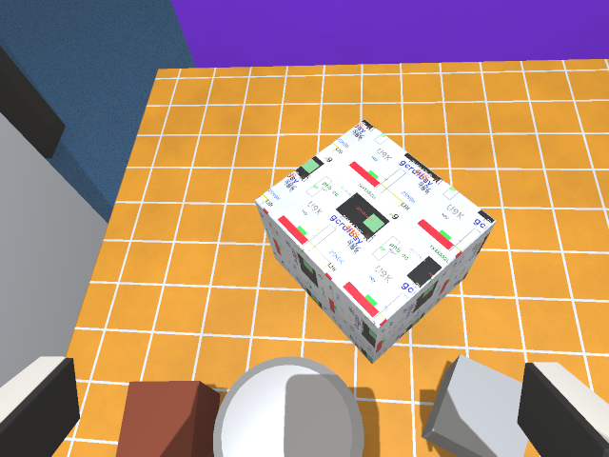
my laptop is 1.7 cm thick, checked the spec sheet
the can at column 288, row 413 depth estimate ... 15.7 cm
